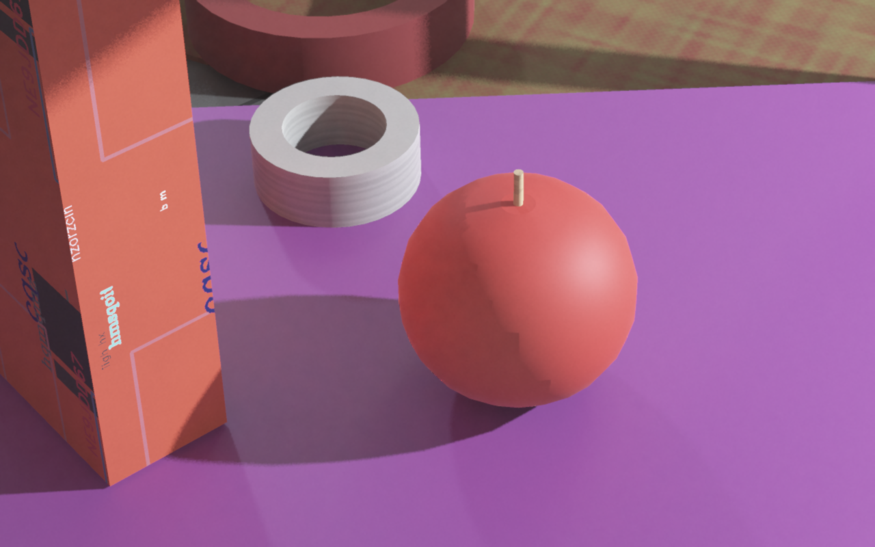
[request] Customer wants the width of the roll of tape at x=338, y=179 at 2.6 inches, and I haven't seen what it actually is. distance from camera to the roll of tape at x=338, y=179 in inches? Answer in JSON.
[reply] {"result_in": 24.6}
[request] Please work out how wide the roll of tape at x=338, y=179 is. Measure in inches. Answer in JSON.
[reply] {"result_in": 2}
